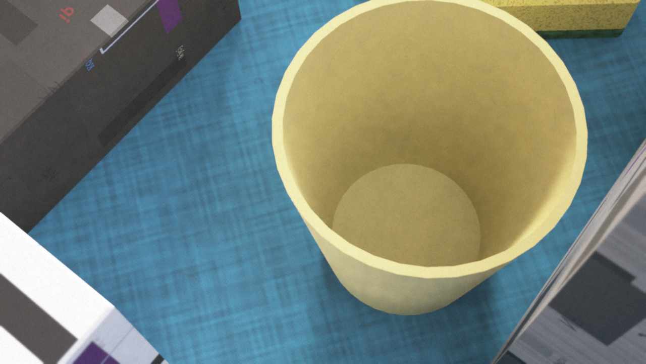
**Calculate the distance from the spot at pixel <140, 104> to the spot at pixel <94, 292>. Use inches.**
~7.5in.

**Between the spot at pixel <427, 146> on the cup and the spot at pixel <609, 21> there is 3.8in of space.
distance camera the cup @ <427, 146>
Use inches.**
~13.6in.

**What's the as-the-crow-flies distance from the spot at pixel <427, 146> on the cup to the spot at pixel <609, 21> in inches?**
3.8in.

